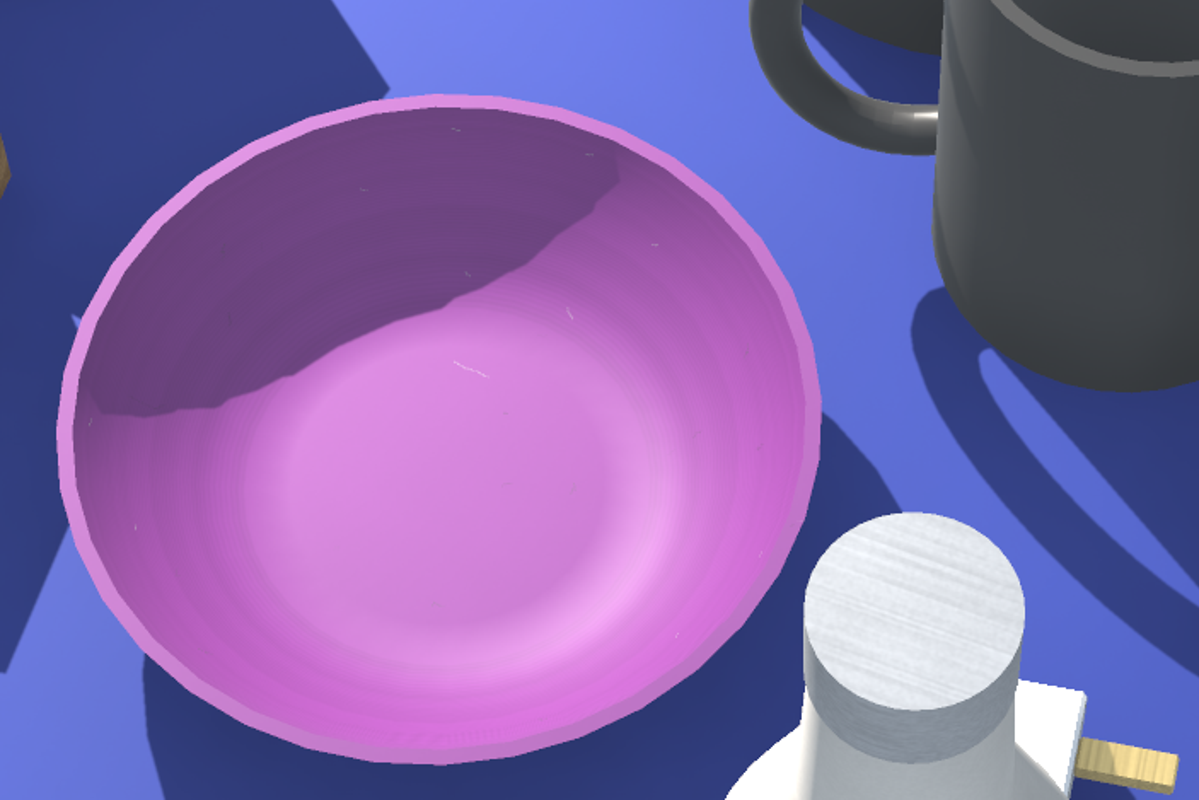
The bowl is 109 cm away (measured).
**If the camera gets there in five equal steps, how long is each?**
21.8 cm

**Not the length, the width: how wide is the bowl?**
16.5 cm

